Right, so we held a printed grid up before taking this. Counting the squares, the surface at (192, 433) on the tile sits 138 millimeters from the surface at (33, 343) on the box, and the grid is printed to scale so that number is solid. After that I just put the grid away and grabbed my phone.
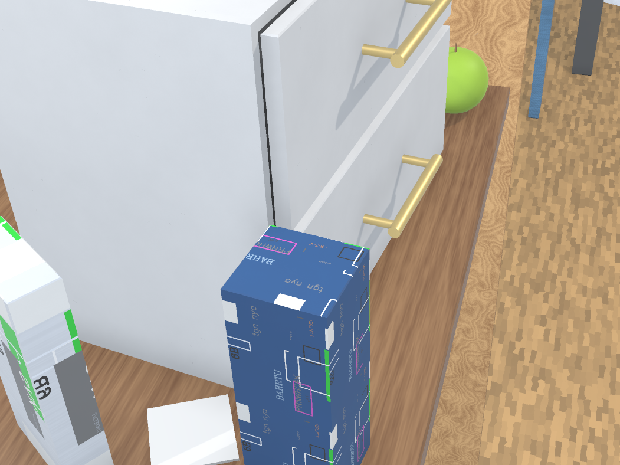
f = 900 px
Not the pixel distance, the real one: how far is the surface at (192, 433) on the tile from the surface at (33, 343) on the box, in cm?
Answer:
The stated value is 13.8 cm.
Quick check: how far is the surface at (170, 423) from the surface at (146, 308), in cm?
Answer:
7.3 cm
